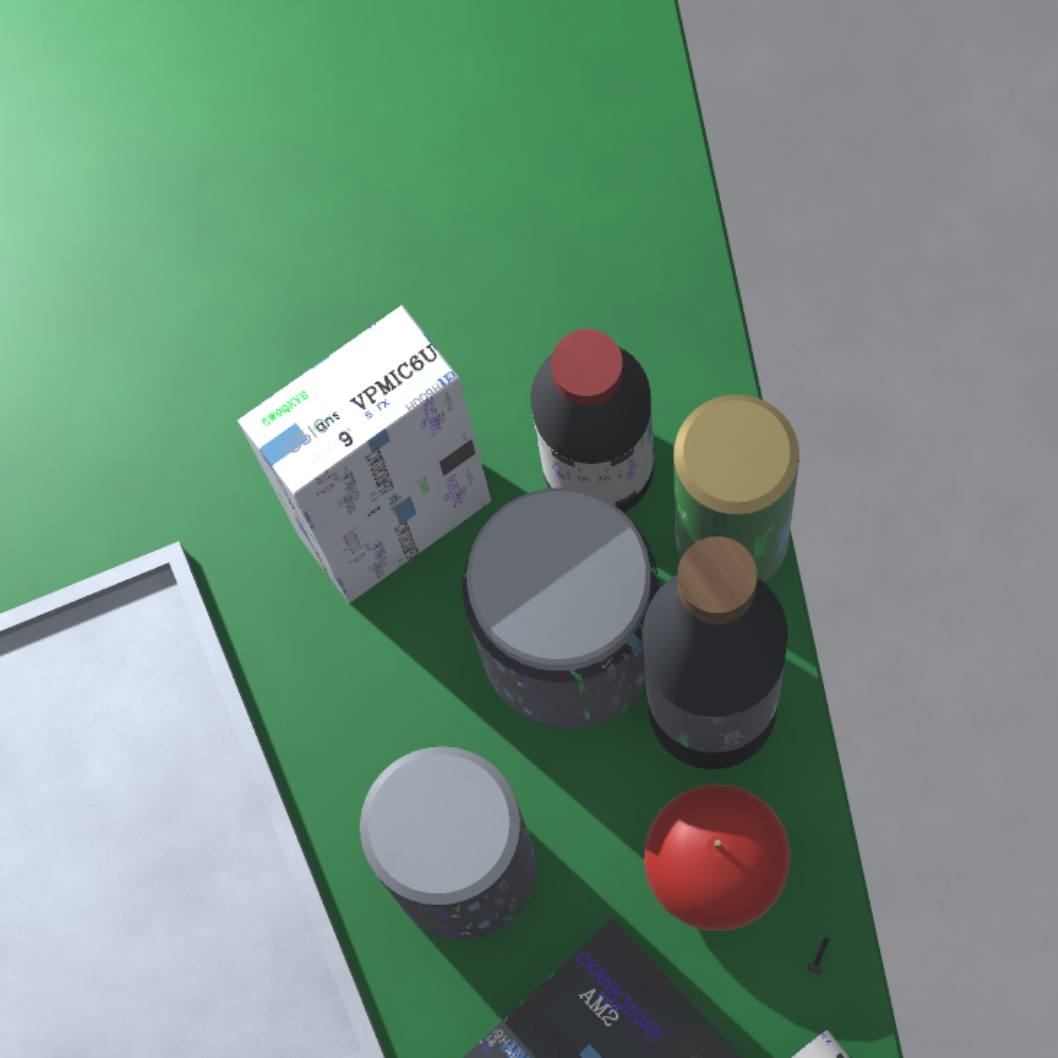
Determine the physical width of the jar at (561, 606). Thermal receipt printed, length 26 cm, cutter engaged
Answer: About 7.7 cm
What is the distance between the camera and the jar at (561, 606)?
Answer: About 108.7 cm
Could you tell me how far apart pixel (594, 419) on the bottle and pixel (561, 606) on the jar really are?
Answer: About 8.4 cm
